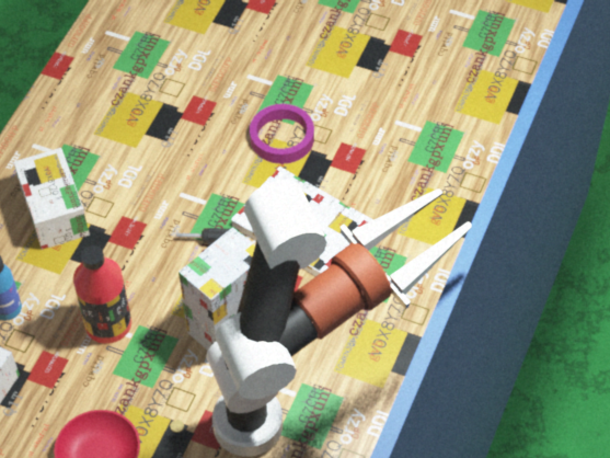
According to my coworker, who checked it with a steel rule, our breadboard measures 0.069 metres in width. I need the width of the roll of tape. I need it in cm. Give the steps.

Depth: about 231.5 cm
Endpoints: (250, 134), (313, 134)
Span in the image = 313 - 250 = 63 px
Focal length: about 1540 px
Physical span = depth * span in the image / focal length = 231.5 * 63 / 1540 = 9.5 cm
